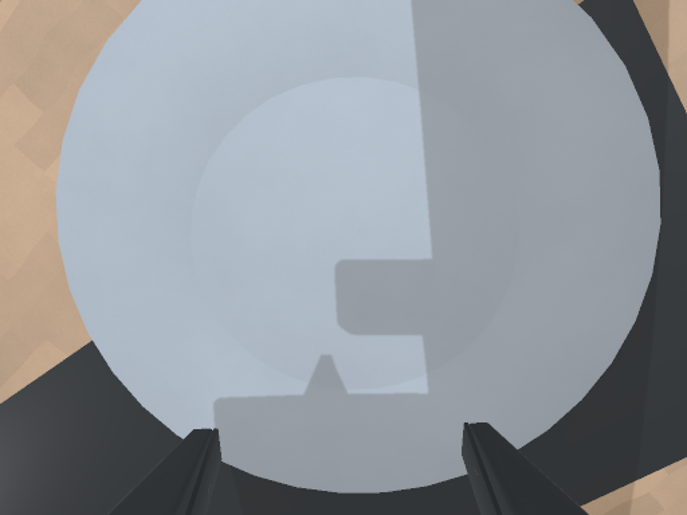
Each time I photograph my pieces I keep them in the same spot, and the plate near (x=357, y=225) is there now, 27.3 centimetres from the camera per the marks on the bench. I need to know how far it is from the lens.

27.3 centimetres.

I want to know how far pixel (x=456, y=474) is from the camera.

30.8 centimetres.

